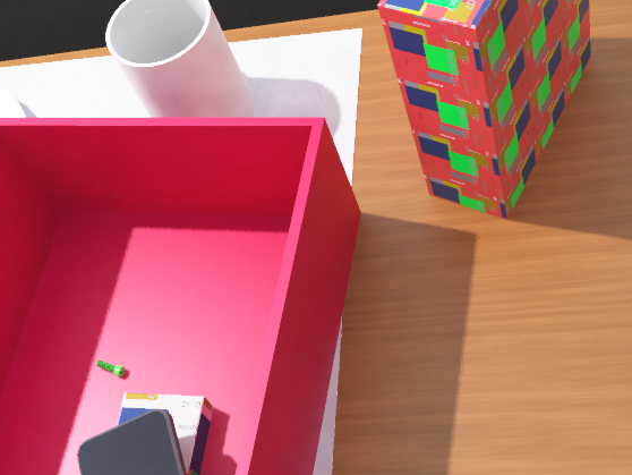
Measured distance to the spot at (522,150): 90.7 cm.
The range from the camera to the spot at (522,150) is 90.7 cm.
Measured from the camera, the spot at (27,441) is 93.2 cm away.
